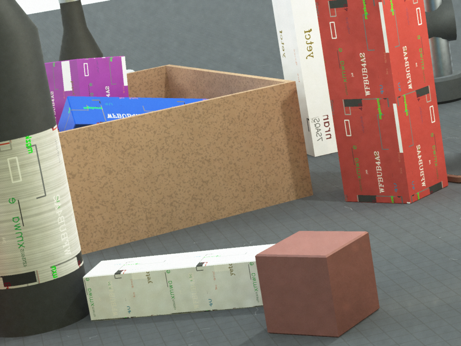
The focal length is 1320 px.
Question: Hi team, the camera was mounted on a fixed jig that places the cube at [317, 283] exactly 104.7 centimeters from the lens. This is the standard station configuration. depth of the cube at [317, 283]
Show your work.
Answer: Distance from the camera = 104.7 cm (as stated)
No estimate is needed, so the answer is 104.7 cm.
